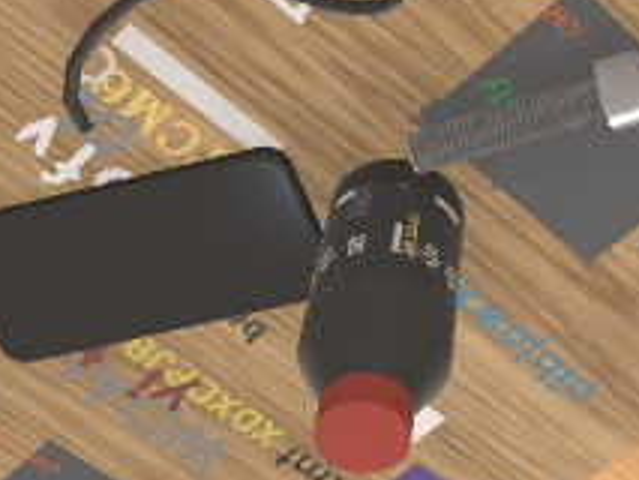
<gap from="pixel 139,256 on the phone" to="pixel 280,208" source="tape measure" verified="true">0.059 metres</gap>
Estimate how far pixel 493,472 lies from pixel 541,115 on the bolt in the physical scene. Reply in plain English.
Taking depth into account, pixel 541,115 on the bolt and pixel 493,472 are 0.191 metres apart.
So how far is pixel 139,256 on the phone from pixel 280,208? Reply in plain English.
As the crow flies, pixel 139,256 on the phone to pixel 280,208 is 0.059 metres.
